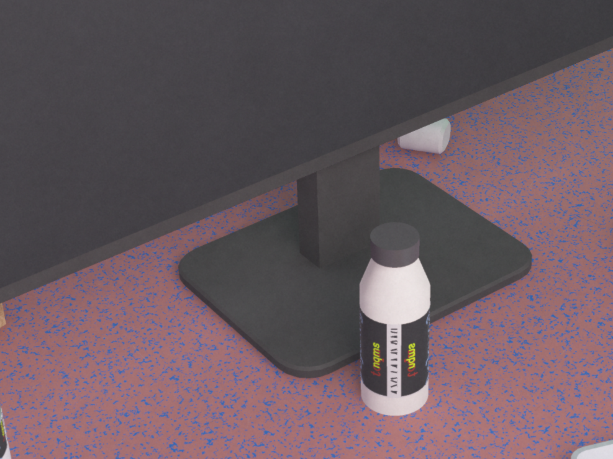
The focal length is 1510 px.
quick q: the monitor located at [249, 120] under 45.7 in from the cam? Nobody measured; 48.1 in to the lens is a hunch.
Yes
